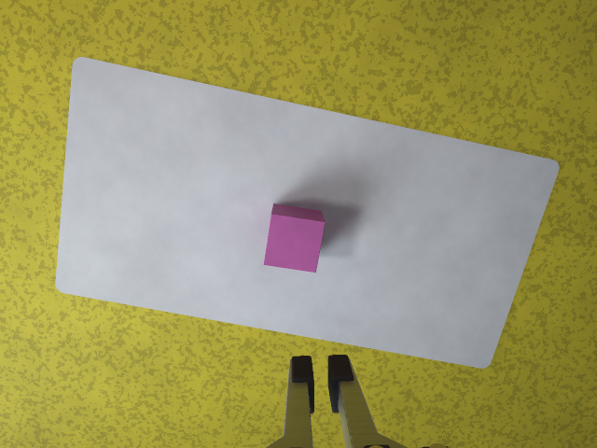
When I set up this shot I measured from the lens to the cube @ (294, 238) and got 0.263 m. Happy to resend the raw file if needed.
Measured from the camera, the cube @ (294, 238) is 0.263 m away.
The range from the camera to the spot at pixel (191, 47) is 0.268 m.
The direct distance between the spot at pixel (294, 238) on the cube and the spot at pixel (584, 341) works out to 0.251 m.
